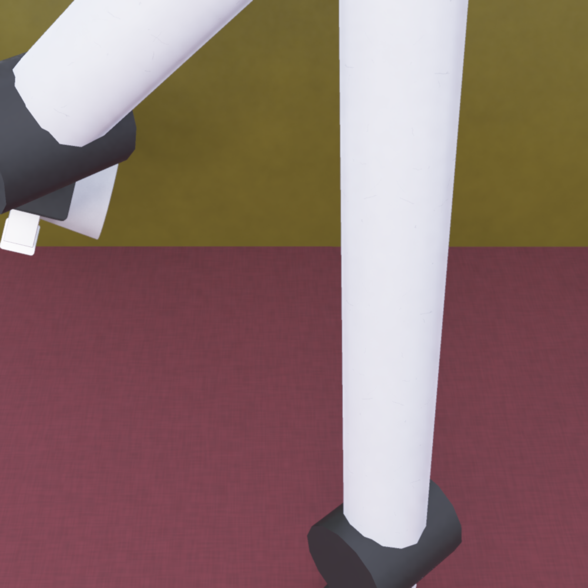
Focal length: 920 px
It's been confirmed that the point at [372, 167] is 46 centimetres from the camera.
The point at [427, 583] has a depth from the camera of 85 centimetres.
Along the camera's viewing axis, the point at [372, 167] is 46 centimetres out.
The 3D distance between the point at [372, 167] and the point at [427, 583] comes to 52 centimetres.
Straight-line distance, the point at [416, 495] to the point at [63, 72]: 35 centimetres.
